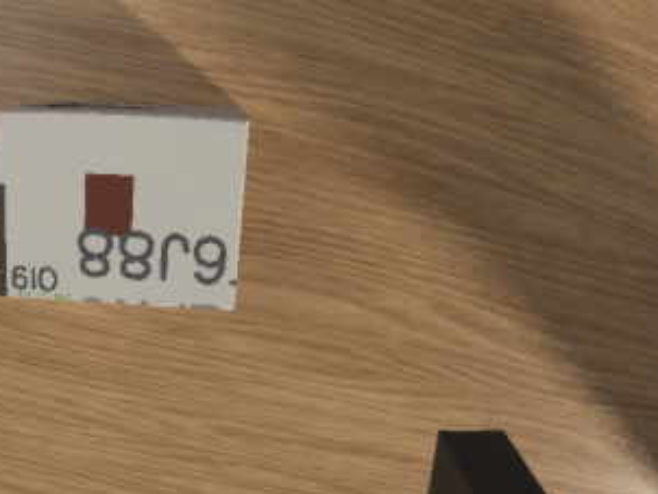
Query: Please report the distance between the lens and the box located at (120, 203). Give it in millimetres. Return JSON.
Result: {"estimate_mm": 171}
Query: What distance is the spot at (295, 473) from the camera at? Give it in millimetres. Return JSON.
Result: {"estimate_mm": 270}
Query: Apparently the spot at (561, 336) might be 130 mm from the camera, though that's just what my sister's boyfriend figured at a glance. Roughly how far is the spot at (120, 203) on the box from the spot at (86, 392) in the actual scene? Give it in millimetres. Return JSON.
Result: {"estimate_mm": 110}
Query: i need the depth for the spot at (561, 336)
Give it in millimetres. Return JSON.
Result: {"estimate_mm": 271}
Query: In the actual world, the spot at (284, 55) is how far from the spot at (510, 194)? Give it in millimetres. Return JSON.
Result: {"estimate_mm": 97}
